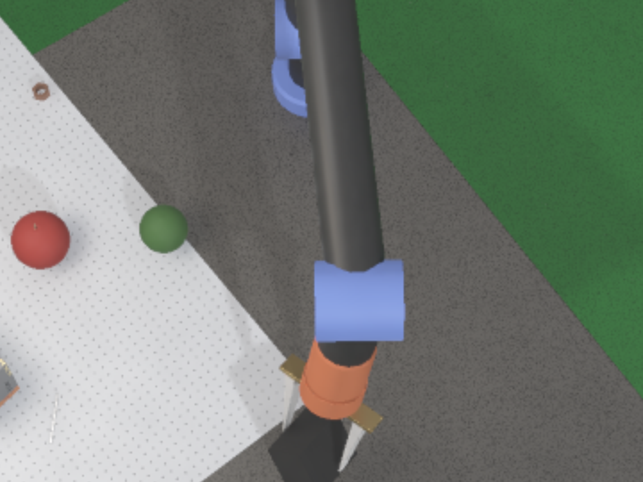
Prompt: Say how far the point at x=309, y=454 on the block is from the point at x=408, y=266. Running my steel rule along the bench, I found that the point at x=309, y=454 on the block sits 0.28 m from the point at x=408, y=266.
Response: 0.28 m

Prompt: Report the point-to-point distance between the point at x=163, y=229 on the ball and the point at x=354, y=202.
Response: 0.39 m

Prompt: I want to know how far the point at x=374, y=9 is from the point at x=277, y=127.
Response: 1.03 m

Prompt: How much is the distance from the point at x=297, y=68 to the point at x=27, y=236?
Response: 0.34 m

